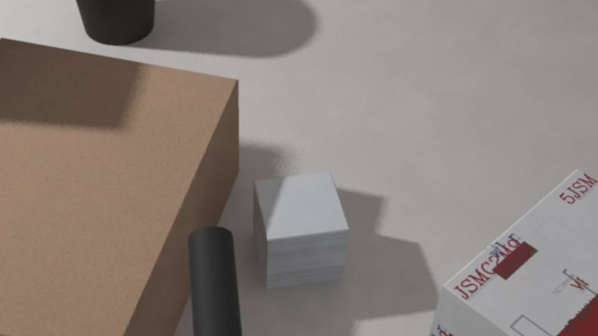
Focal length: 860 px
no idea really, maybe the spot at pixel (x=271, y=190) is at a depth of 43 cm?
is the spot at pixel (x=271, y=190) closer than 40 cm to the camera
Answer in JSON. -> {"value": false}
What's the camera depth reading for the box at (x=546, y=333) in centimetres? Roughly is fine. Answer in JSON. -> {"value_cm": 32}
